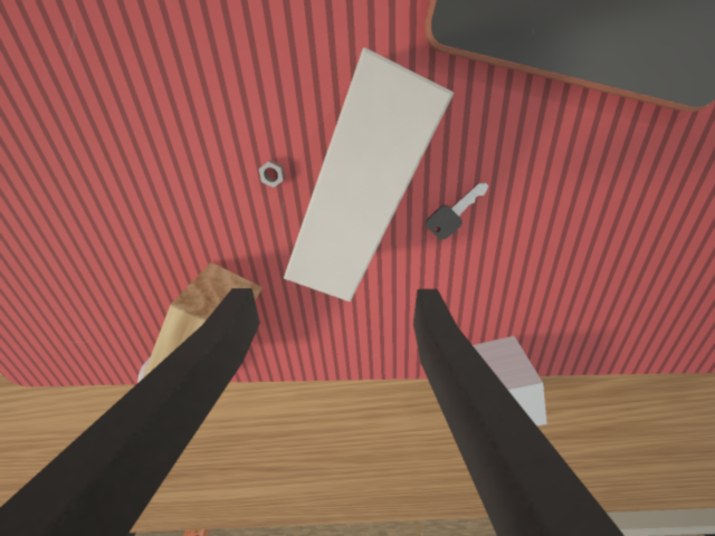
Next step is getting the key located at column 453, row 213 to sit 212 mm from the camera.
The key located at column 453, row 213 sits 191 mm from the camera.
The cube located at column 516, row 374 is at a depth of 213 mm.
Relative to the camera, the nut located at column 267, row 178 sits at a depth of 183 mm.
